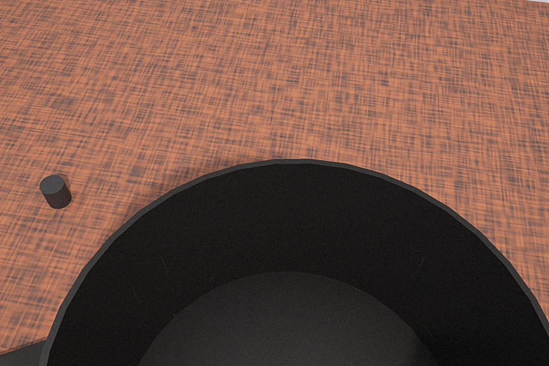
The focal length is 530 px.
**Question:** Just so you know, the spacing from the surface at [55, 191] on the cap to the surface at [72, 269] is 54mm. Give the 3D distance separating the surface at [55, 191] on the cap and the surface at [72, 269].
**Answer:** According to the information above, 54mm.

